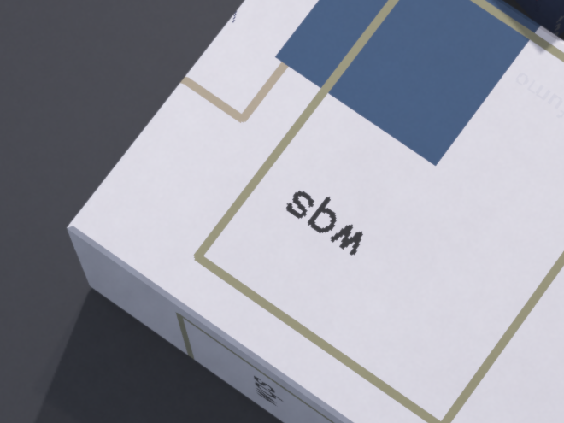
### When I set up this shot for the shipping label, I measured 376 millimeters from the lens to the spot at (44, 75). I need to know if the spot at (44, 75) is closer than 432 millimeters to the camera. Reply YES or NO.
YES

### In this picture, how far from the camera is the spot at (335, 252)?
334 millimeters

